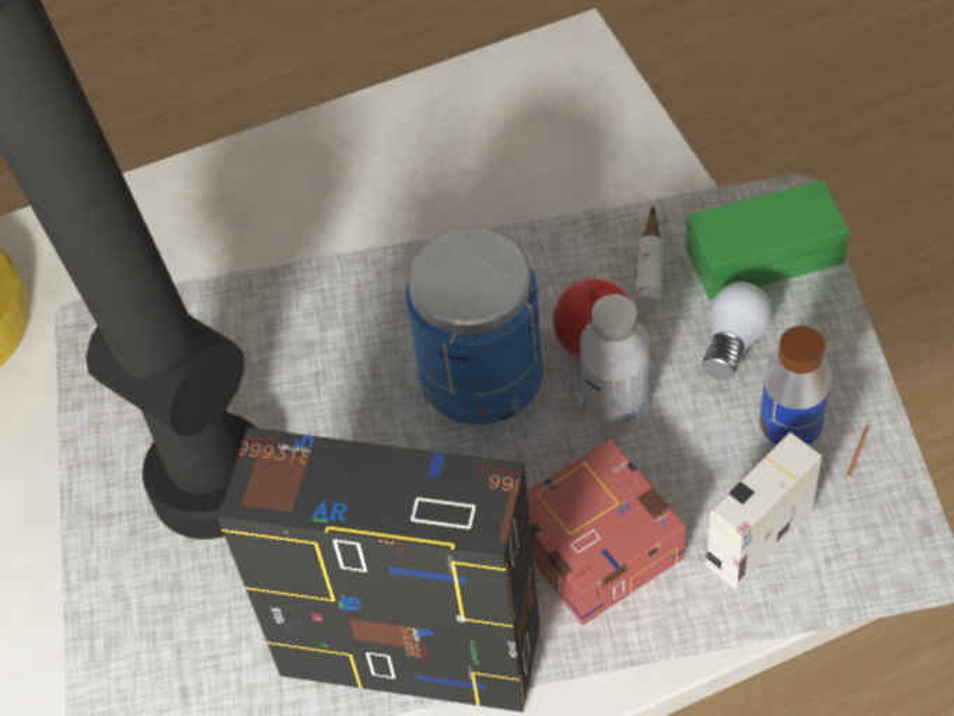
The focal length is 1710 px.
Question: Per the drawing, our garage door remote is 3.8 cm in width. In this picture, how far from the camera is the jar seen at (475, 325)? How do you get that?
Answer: Physical span ≈ 8.6 cm
Edges: (412, 330), (538, 321)
Apparent span = √((538 − 412)² + (330 − 321)²) = 126 px
Depth = focal length × physical span / apparent span = 1710 × 8.6 / 126 = 116.7 cm
